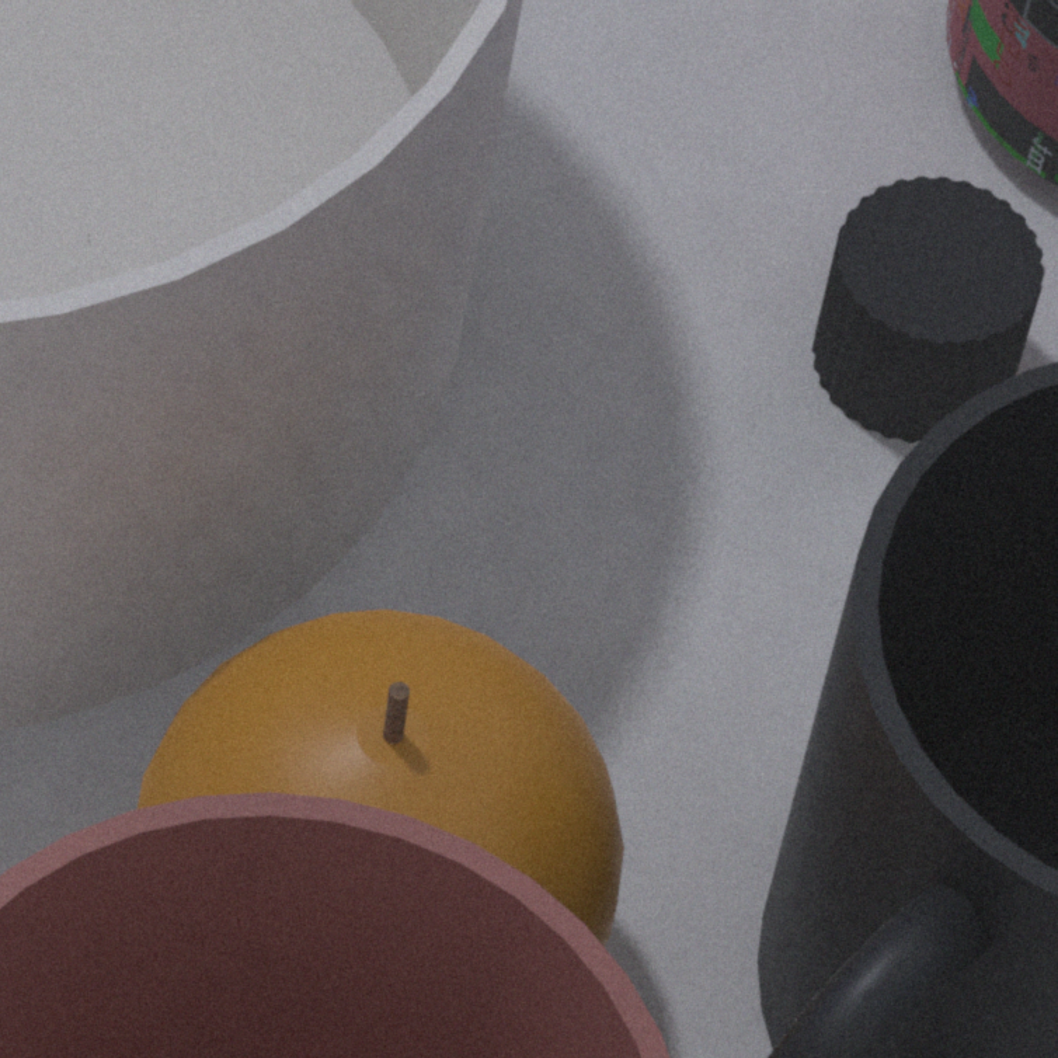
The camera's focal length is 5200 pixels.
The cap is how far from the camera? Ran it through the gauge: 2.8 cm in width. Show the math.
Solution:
Physical size ~ 2.8 cm (given)
Endpoints: (827, 286), (1028, 333)
Size in pixels = sqrt((1028 - 827)**2 + (333 - 286)**2) = 206 px
Distance from the camera = focal length * physical size / size in pixels = 5200 * 2.8 / 206 = 70.7 cm
